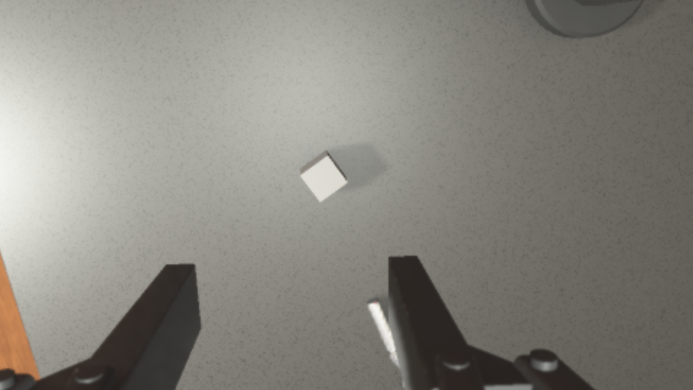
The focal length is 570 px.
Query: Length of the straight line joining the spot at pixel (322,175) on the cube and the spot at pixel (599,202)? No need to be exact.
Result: 23 centimetres
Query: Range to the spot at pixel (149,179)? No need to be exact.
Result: 44 centimetres
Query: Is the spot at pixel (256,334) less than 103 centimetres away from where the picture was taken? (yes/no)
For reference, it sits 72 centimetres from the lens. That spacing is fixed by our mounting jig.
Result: yes
